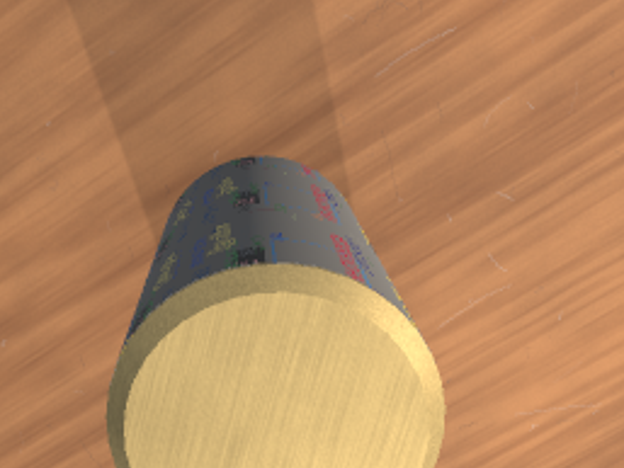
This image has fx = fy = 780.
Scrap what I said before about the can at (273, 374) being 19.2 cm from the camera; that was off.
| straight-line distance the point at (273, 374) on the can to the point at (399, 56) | 13.9 cm. |
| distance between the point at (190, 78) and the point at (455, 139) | 8.7 cm. |
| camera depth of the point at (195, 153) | 25.4 cm. |
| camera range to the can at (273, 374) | 14.4 cm. |
